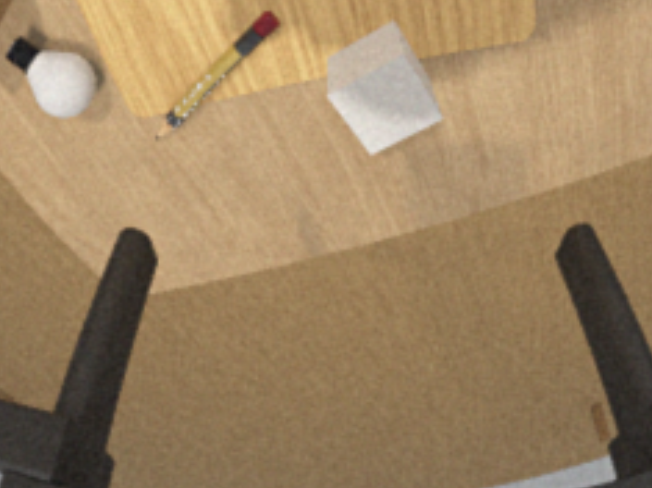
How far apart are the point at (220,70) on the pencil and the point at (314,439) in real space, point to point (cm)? 249.3 cm
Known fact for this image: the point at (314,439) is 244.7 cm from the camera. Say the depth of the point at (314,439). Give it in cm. 244.7 cm
